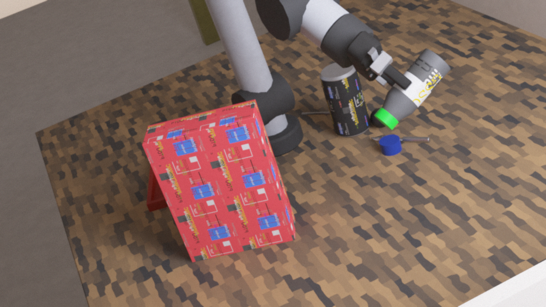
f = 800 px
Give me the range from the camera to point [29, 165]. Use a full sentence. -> Point [29, 165] has a depth from the camera of 3.353 m.
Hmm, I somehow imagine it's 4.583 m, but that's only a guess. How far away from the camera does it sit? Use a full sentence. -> Along the camera's viewing axis, point [29, 165] is 3.353 m out.
